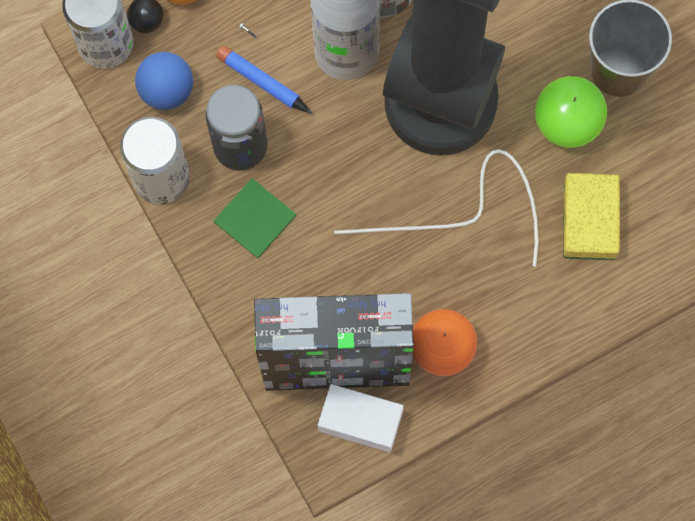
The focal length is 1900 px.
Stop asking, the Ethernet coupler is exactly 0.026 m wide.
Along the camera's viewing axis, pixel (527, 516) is 2.84 m out.
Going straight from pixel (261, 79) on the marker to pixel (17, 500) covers 0.7 m.
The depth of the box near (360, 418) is 2.07 m.
